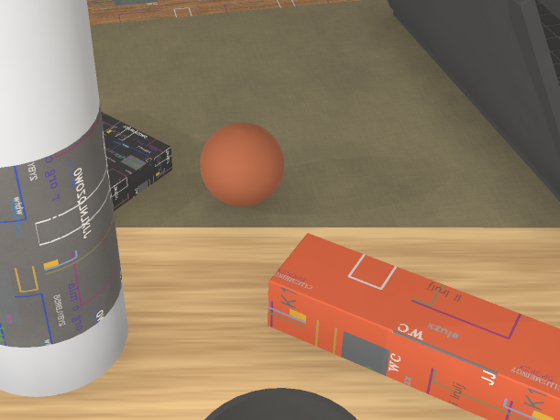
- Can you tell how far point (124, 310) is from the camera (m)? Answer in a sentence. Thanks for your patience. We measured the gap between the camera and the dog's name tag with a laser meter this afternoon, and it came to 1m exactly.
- Point (124, 310) has a depth from the camera of 0.508m.
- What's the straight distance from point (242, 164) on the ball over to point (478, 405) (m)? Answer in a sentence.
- Between point (242, 164) on the ball and point (478, 405), the distance is 0.208m.
